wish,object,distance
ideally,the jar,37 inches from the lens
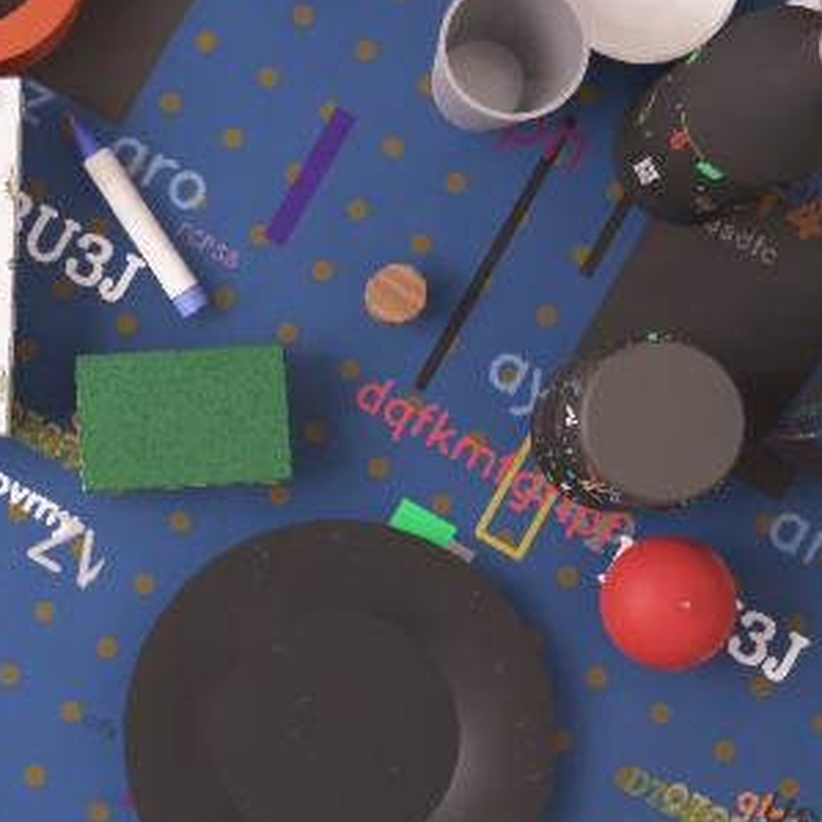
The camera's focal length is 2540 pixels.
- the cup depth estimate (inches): 51
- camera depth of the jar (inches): 46
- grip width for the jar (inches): 3
